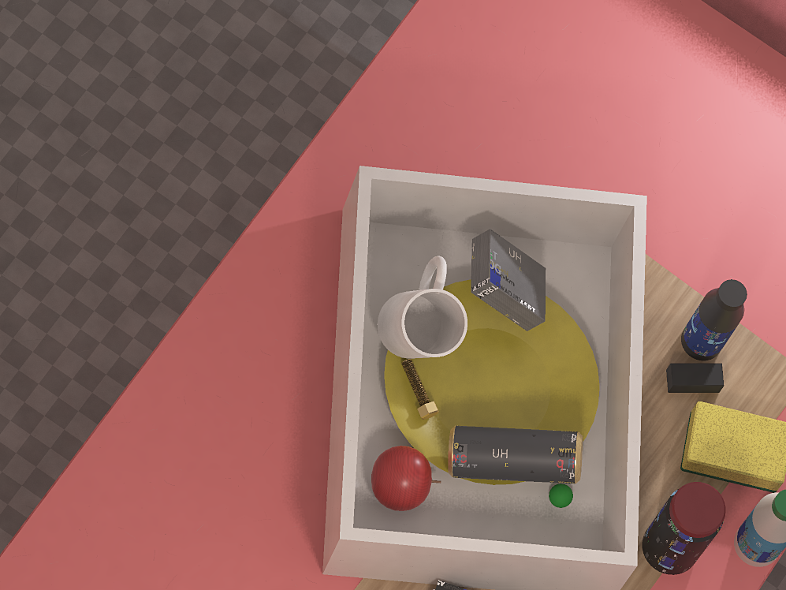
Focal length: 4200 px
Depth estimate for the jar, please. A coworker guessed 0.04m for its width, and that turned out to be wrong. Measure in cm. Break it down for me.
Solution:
Physical size ≈ 5.9 cm
Endpoints: (660, 510), (708, 545)
Size in pixels = √((708 - 660)² + (545 - 510)²) = 59 px
Depth = focal length × physical size / size in pixels = 4200 × 5.9 / 59 = 420.0 cm
